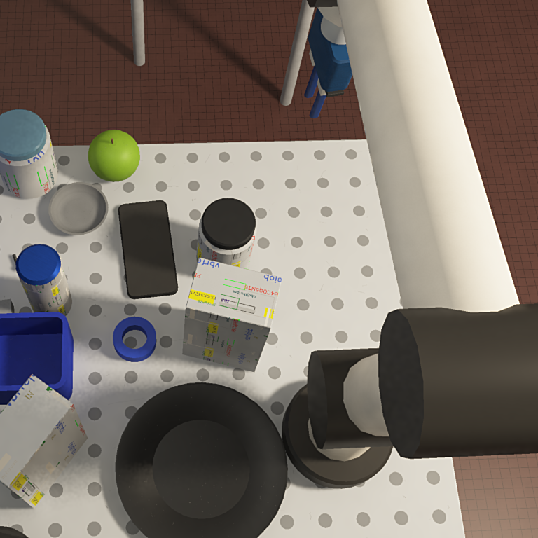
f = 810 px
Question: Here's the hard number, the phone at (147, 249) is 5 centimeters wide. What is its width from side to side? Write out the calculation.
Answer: Real span ≈ 5.0 cm (given)
So the width is 5.0 cm.
